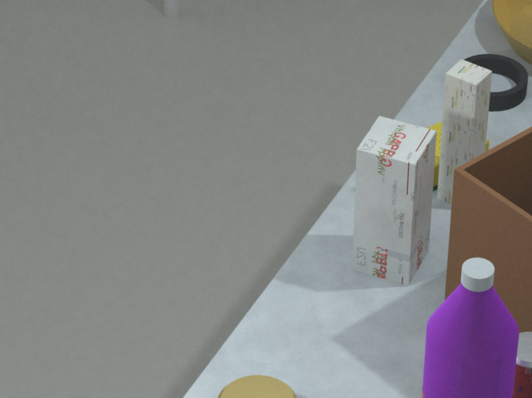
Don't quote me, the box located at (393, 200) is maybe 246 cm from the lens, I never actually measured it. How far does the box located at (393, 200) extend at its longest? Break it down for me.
Depth: about 224.8 cm
Opposite edges: (387, 279), (397, 121)
Apparent size = sqrt((397 - 387)^2 + (279 - 121)^2) = 158 px
Focal length: about 1980 px
True size = depth * apparent size / focal length = 224.8 * 158 / 1980 = 17.9 cm
